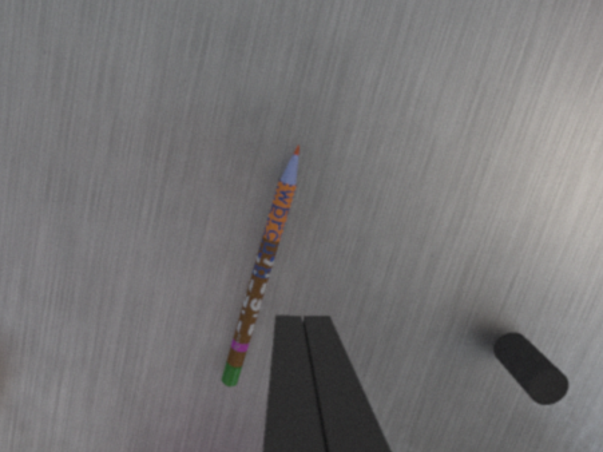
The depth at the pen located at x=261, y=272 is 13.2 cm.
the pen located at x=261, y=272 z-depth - 13.2 cm
